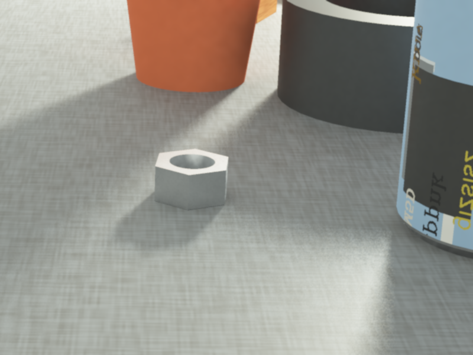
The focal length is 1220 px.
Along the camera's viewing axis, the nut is 434 millimeters out.
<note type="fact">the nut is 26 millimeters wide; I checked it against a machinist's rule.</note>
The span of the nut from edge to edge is 26 millimeters.
